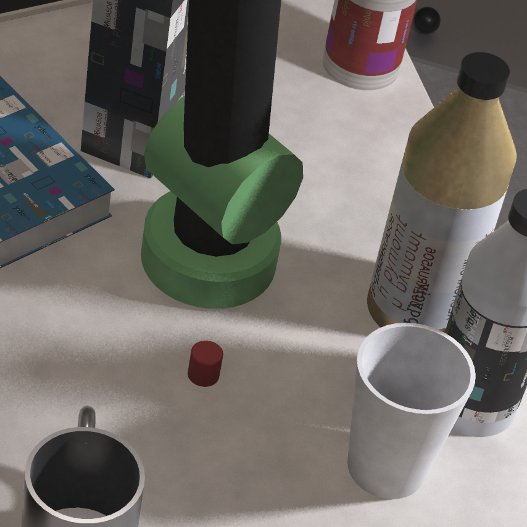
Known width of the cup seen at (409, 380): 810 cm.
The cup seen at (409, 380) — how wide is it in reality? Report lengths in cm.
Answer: Roughly 6.5 cm. The 810 cm figure must have the wrong number or unit.
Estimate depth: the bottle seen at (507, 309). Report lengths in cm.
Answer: about 108.9 cm
